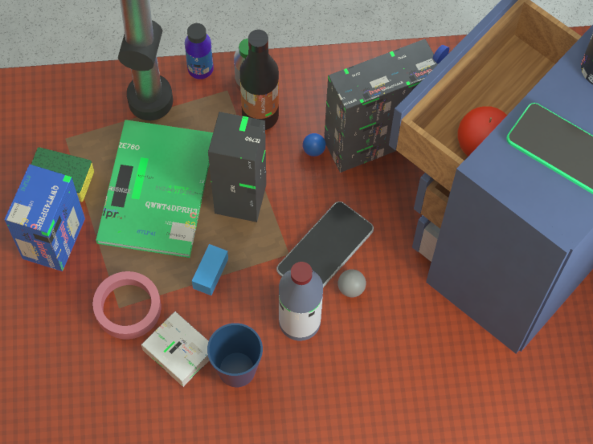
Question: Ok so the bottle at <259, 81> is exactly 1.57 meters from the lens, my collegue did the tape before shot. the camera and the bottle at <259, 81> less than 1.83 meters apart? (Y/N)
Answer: Y

